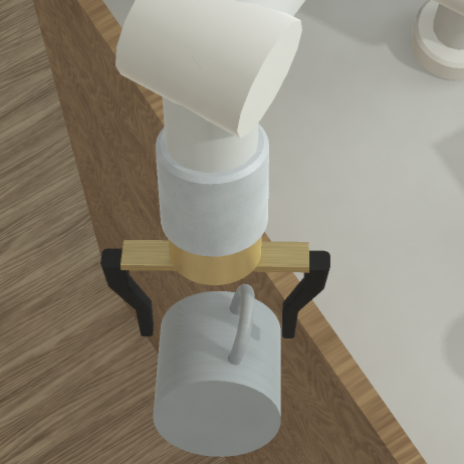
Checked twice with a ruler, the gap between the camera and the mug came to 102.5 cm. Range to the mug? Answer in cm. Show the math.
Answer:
Distance from the camera ~ 102.5 cm (your figure)
Answer: 102.5 cm
